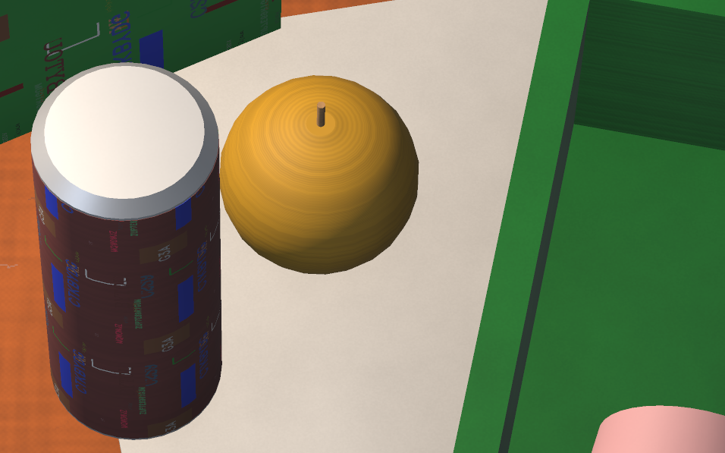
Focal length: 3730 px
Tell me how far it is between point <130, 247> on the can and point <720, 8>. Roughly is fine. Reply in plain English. A straight line from point <130, 247> on the can to point <720, 8> would be 8 inches long.
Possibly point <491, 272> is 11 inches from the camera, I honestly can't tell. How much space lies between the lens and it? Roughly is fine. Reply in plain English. Point <491, 272> is at a depth of 43 inches.
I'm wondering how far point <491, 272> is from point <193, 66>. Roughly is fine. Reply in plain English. The vector from point <193, 66> to point <491, 272> has a length of 7 inches.
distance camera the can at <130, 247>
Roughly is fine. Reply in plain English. Measured from the camera, the can at <130, 247> is 41 inches away.
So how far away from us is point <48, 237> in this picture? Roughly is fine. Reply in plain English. Point <48, 237> is at a depth of 42 inches.
